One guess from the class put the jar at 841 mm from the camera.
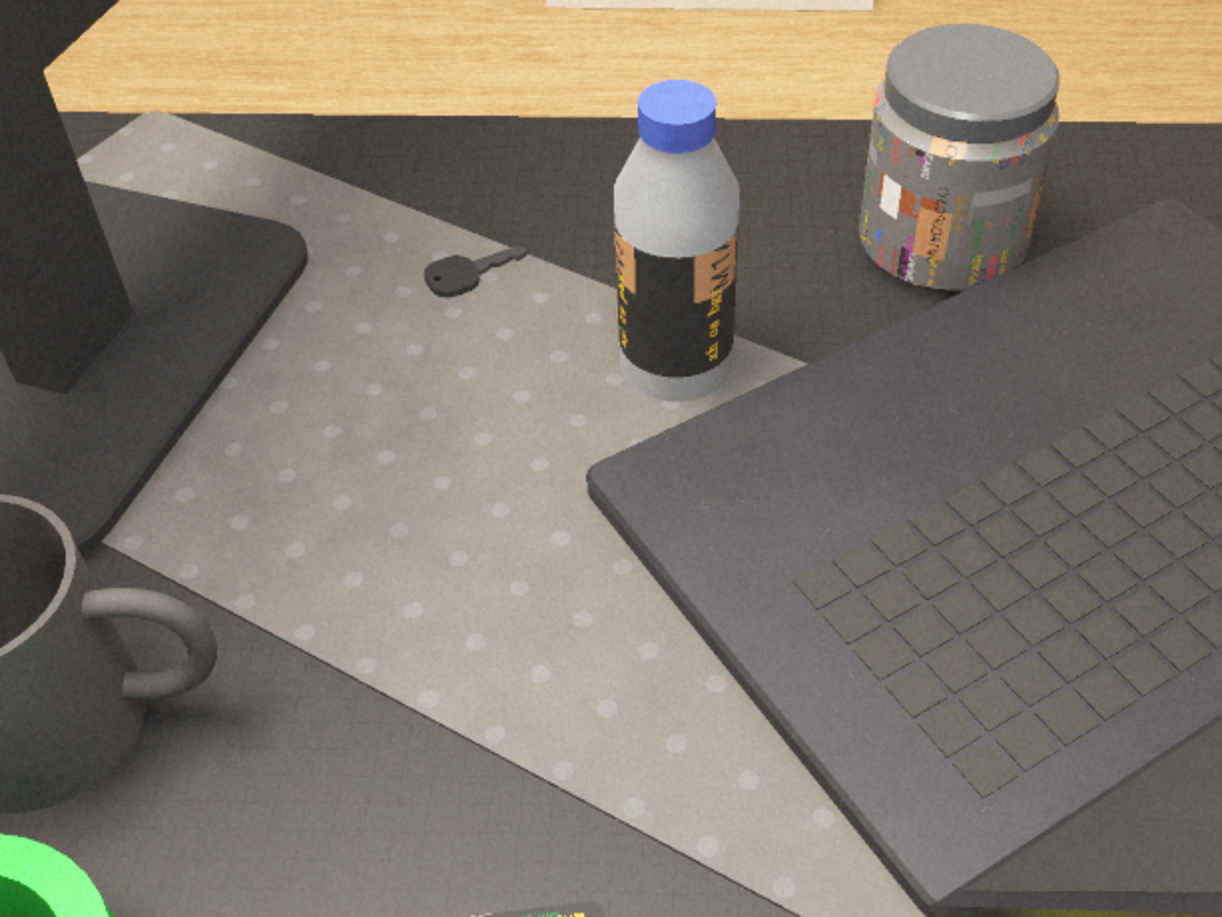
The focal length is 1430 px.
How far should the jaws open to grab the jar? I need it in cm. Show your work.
Distance ~ 64.5 cm
Edge pixels: (869, 146), (1045, 168)
Span in pixels = sqrt((1045 - 869)**2 + (168 - 146)**2) = 177 px
Real span = distance * span in pixels / focal length = 64.5 * 177 / 1430 = 8.0 cm
